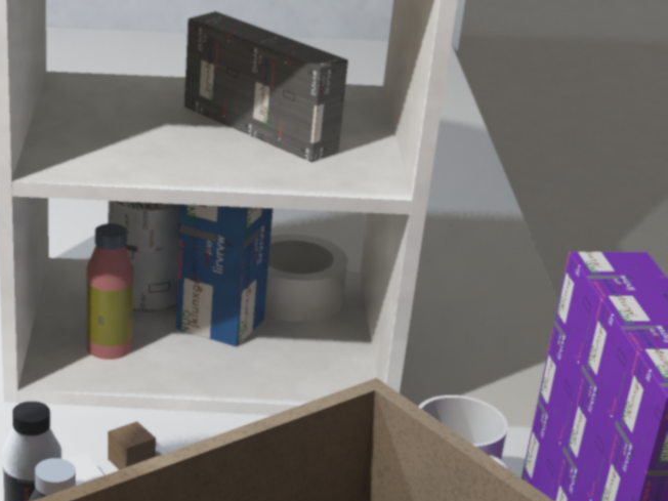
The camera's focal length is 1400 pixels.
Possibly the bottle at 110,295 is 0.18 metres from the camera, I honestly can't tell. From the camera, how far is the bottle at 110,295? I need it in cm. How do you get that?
True size ≈ 13.5 cm
Edge pixels: (109, 223), (109, 359)
Size in pixels = 359 - 223 = 136 px
Depth = focal length · true size / size in pixels = 1400 · 13.5 / 136 = 139.0 cm
